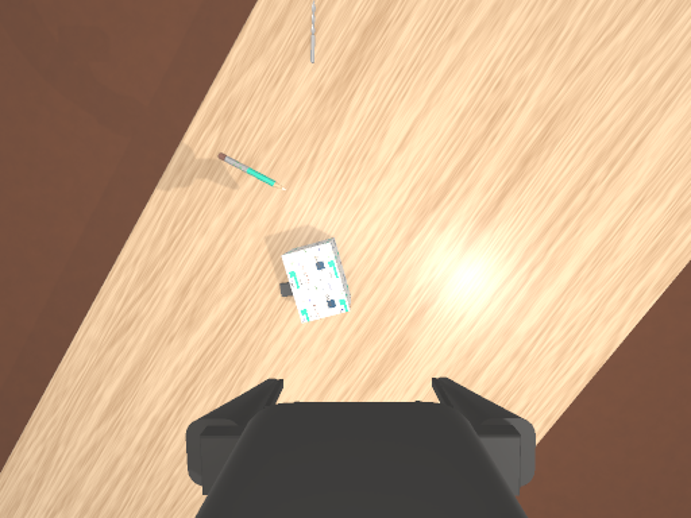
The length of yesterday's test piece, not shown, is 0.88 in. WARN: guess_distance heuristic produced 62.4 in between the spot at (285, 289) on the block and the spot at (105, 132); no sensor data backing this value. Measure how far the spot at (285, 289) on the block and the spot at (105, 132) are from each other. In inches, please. They're about 54 in apart.
